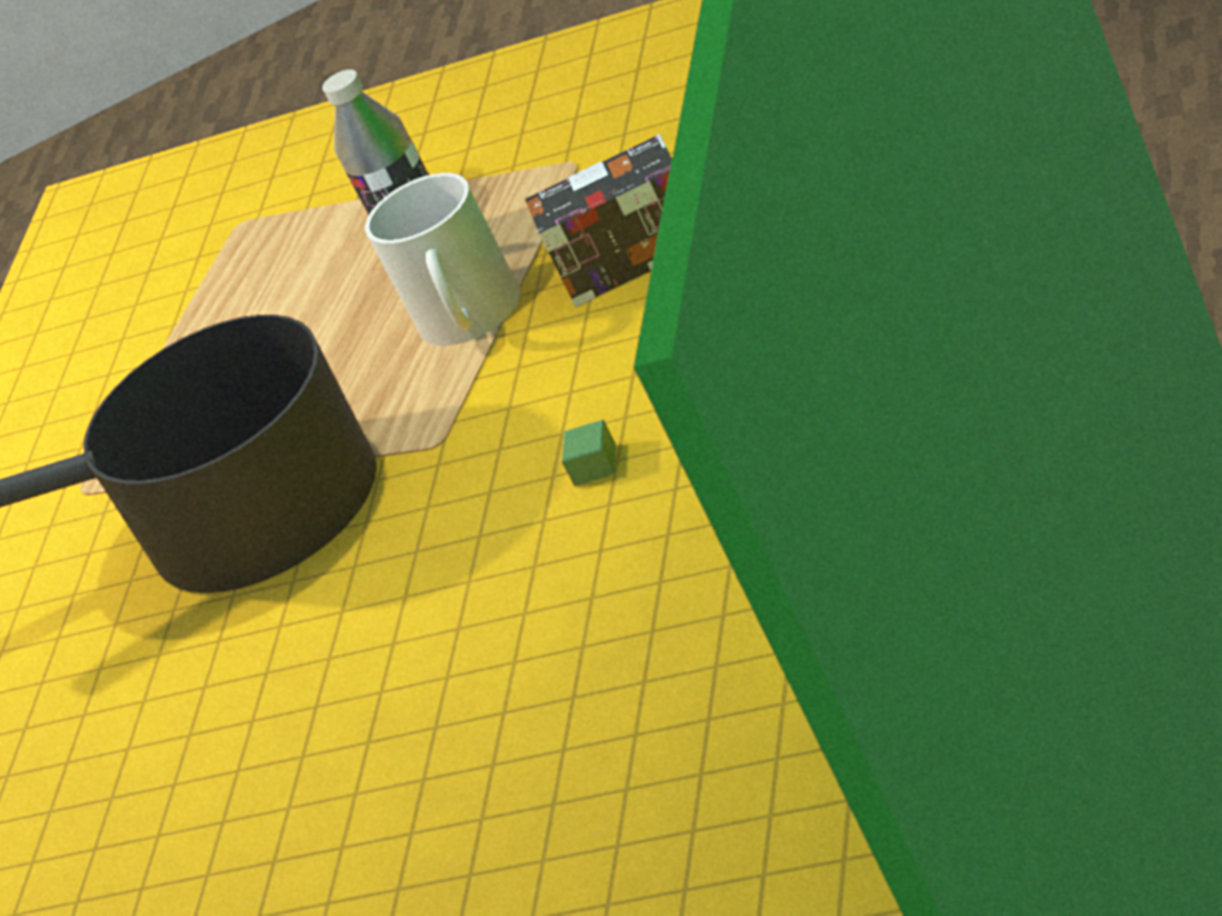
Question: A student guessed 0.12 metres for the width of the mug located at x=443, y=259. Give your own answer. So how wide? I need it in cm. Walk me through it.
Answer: Distance ≈ 268.3 cm
Opposite edges: (394, 284), (492, 235)
Apparent span = sqrt((492 - 394)^2 + (284 - 235)^2) = 110 px
Focal length ≈ 3380 px
True span = distance * apparent span / focal length = 268.3 * 110 / 3380 = 8.7 cm
